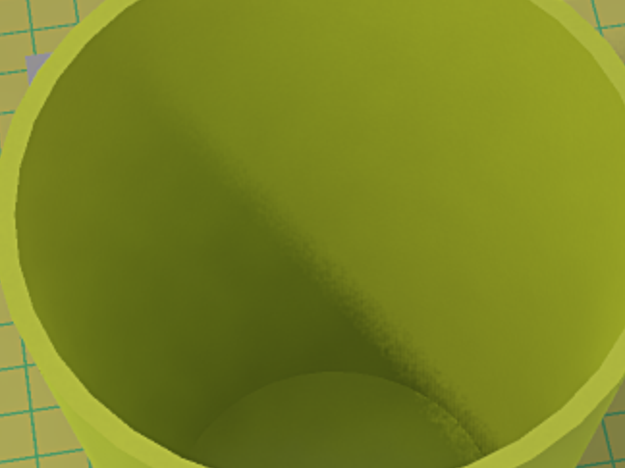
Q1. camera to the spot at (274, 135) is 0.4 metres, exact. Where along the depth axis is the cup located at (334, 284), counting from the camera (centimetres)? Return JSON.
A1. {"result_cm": 43.6}

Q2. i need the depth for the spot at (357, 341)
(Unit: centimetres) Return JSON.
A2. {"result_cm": 45.1}

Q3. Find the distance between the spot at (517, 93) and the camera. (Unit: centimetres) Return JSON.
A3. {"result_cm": 37.5}

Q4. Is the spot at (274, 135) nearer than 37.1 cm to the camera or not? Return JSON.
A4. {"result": false}

